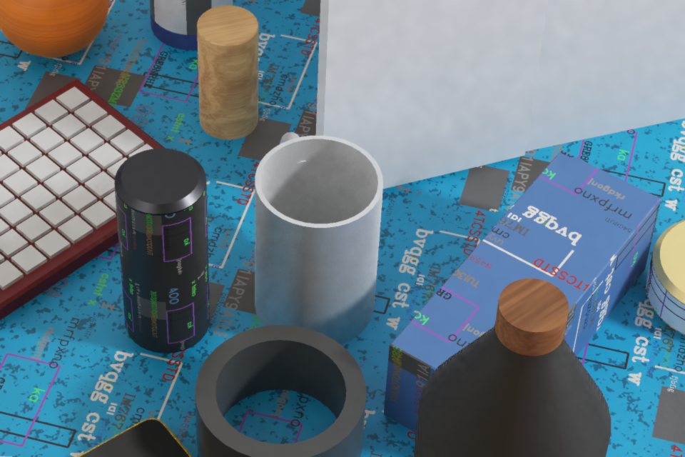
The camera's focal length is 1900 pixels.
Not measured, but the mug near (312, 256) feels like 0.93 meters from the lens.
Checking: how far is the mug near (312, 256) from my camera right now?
approx. 1.122 meters
